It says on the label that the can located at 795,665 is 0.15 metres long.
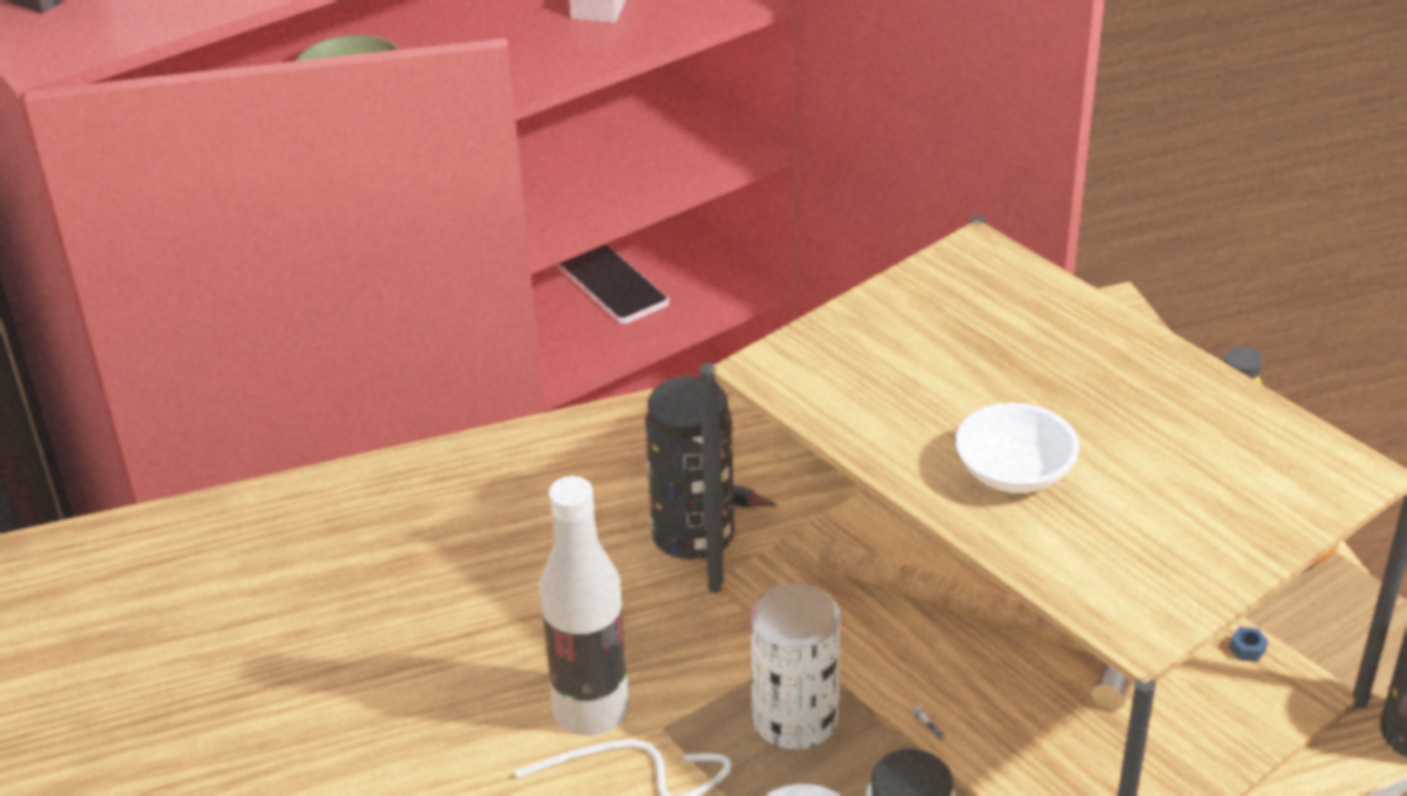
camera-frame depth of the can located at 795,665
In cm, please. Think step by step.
Real span = 15.0 cm, as given
Edge pixels: (795, 584), (795, 748)
Span in the image = 748 - 584 = 164 px
Focal length ≈ 2040 px
Distance from the camera = focal length × real span / span in the image = 2040 × 15.0 / 164 = 186.6 cm
